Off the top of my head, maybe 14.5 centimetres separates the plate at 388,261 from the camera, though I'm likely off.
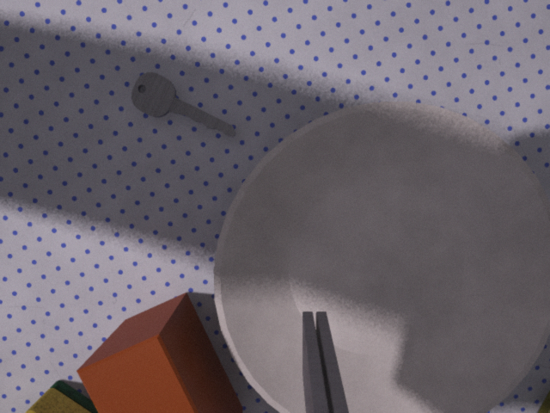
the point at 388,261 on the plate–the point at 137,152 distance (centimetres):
13.8
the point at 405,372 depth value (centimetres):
19.1
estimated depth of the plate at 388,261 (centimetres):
19
